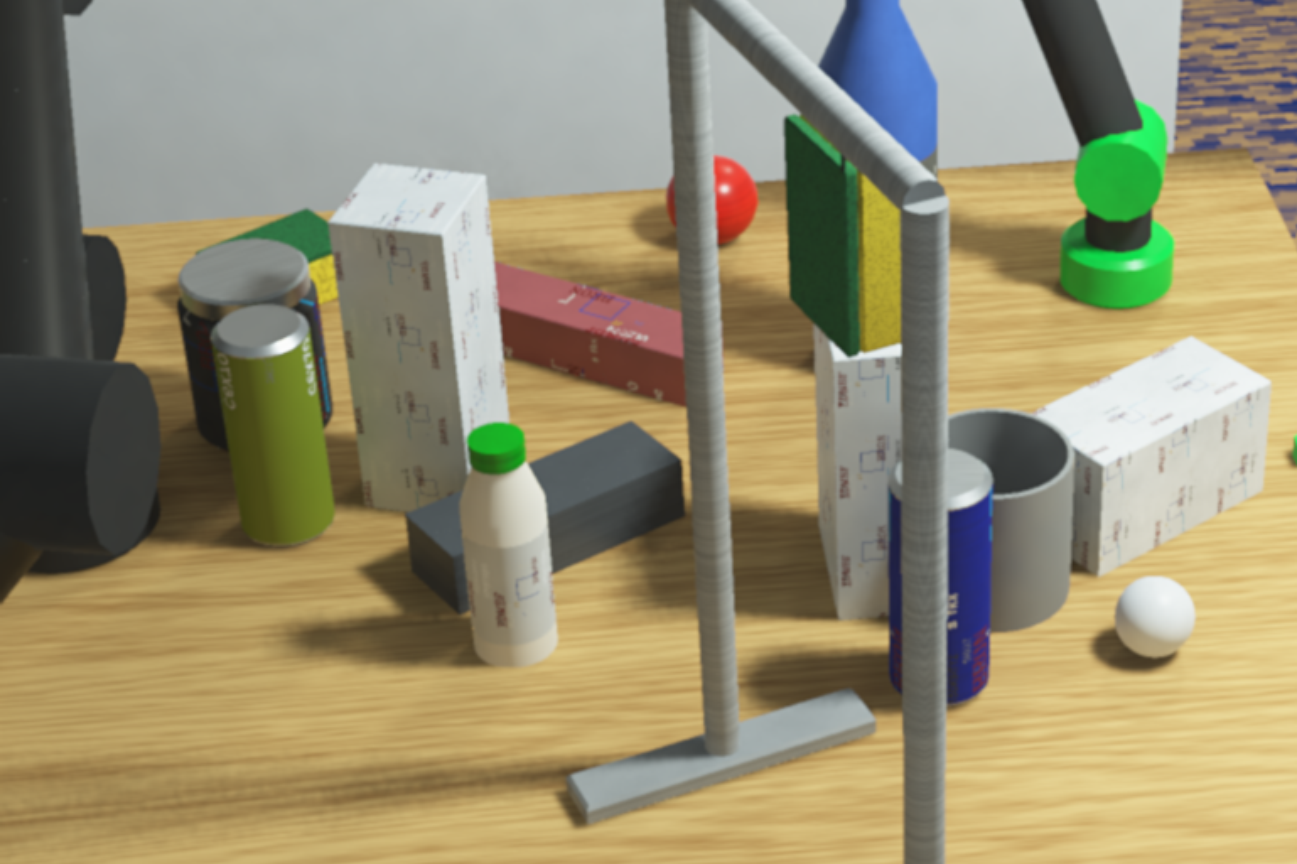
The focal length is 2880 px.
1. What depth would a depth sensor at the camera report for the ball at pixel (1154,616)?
about 152 centimeters
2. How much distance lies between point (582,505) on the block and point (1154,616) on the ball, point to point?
about 33 centimeters
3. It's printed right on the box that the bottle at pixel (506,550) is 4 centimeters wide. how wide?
4 centimeters
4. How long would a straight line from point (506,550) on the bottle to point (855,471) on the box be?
about 17 centimeters
